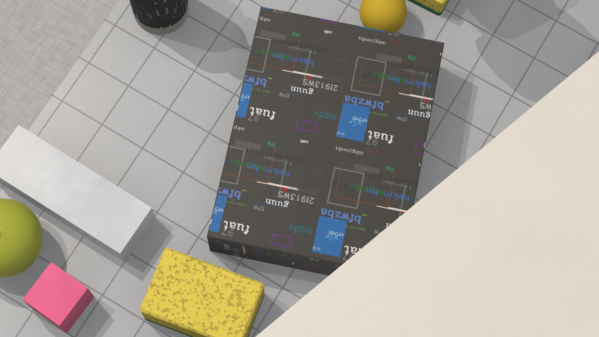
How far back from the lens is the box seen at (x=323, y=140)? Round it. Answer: Roughly 109 cm from the viewpoint.
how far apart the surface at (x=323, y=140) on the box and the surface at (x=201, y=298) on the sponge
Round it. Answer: That's roughly 17 cm.
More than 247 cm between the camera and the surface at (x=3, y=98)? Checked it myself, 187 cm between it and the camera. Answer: no
